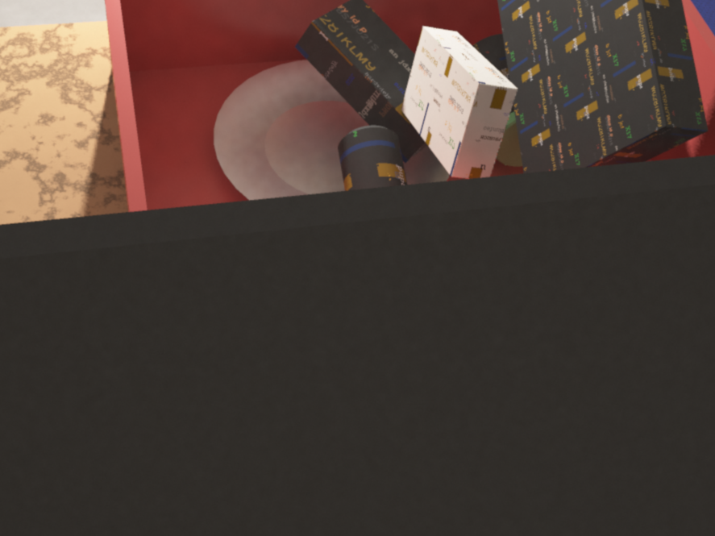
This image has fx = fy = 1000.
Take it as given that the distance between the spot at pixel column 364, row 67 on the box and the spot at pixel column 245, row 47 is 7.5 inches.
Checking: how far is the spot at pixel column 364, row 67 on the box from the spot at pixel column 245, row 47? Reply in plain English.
Going straight from the spot at pixel column 364, row 67 on the box to the spot at pixel column 245, row 47 covers 7.5 inches.
